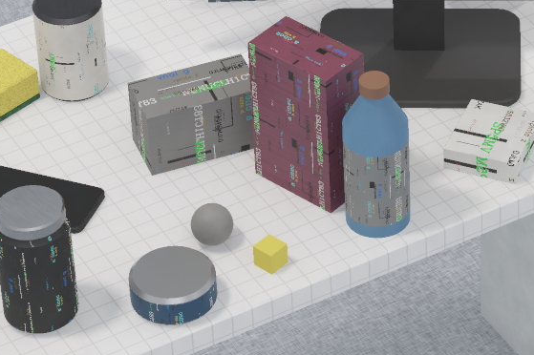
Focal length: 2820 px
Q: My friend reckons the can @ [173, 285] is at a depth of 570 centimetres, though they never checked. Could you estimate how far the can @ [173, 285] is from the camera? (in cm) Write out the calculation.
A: Actual size ≈ 8.4 cm
Opposite edges: (129, 285), (216, 285)
Size in the image = 216 - 129 = 87 px
Distance from the camera = focal length × actual size / size in the image = 2820 × 8.4 / 87 = 272.3 cm
